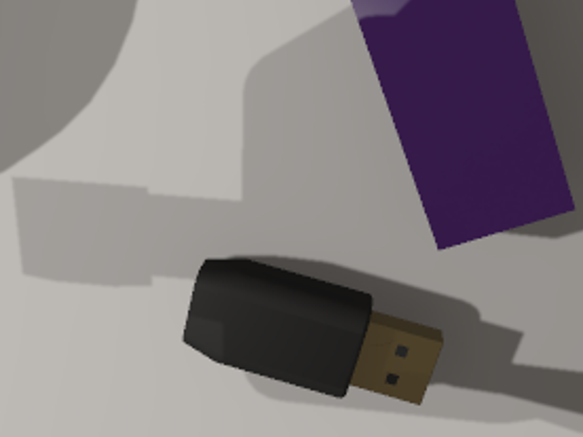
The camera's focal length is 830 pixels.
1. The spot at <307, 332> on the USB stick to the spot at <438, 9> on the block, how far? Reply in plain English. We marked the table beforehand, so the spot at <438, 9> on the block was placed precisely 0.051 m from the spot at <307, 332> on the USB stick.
The vector from the spot at <307, 332> on the USB stick to the spot at <438, 9> on the block has a length of 0.051 m.
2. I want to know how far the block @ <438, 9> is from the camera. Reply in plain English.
Along the camera's viewing axis, the block @ <438, 9> is 0.109 m out.
